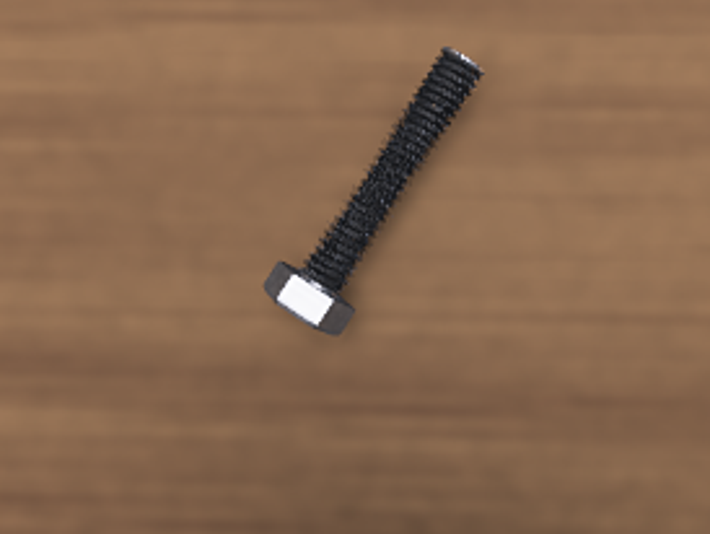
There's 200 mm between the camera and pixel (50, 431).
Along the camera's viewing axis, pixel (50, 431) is 200 mm out.
